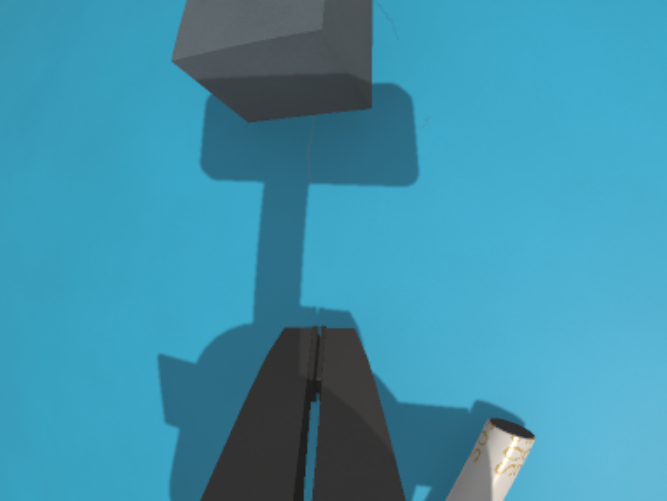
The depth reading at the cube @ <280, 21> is 101 millimetres.
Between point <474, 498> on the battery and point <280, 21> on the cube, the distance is 132 millimetres.
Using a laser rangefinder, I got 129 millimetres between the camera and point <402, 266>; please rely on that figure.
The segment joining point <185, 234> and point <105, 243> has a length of 44 millimetres.
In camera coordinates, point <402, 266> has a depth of 129 millimetres.
